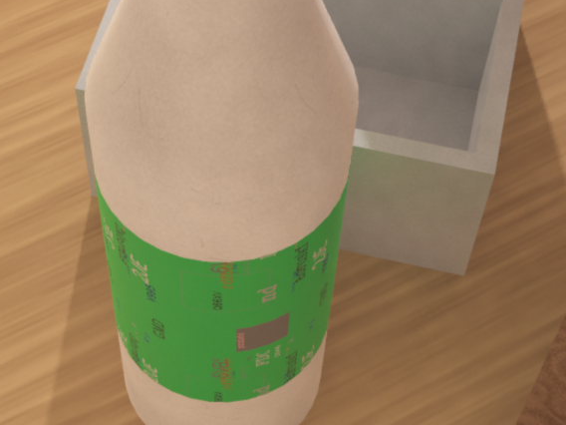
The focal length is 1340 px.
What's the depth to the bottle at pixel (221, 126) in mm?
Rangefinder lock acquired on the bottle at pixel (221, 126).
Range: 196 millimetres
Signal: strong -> 196
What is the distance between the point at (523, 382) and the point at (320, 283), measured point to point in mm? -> 80
